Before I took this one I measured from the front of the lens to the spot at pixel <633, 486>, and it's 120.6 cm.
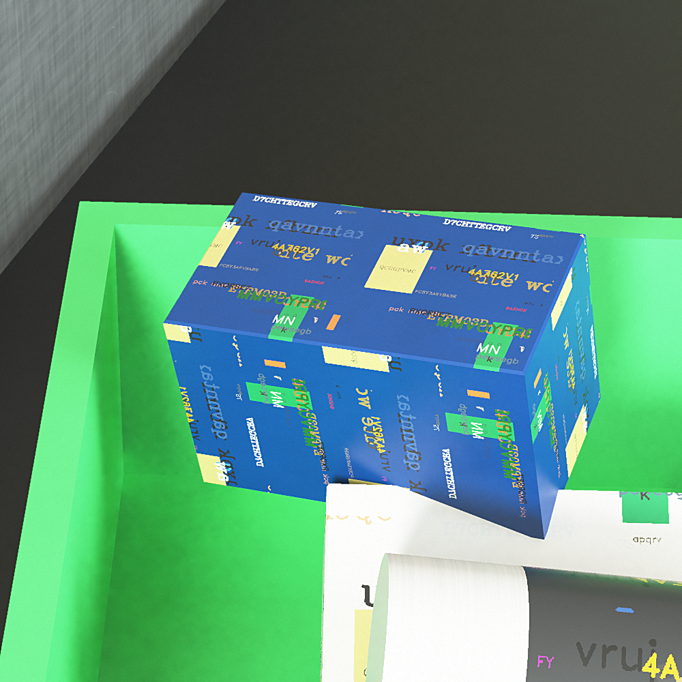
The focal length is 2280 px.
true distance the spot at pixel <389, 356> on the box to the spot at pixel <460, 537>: 9.6 cm.
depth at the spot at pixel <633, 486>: 120.6 cm.
